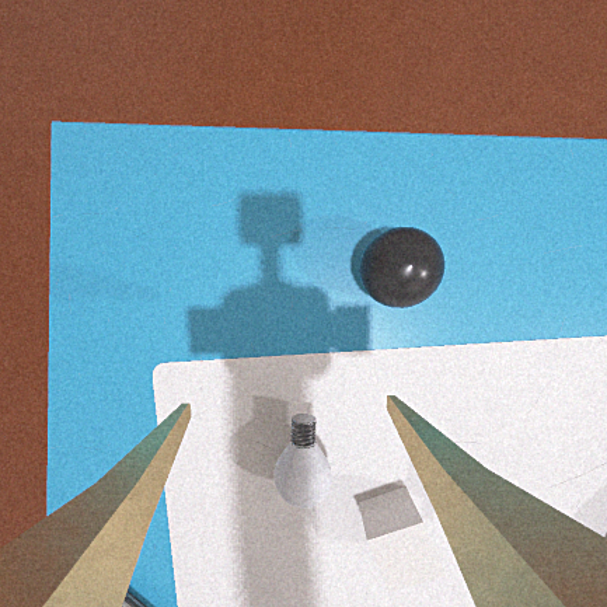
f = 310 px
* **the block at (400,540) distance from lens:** 18.2 centimeters.
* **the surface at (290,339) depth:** 22 centimeters.
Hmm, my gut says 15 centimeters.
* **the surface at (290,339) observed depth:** 22 centimeters.
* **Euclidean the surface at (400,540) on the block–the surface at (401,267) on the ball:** 16.3 centimeters.
